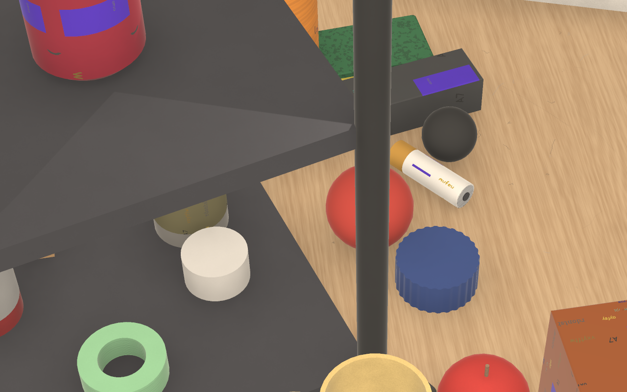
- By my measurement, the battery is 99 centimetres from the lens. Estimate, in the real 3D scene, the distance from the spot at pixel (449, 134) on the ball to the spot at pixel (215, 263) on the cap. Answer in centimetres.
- 21.2 centimetres
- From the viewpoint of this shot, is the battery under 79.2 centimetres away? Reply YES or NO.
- NO
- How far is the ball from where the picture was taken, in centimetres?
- 99.4 centimetres
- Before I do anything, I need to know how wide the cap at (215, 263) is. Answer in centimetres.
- 4.5 centimetres
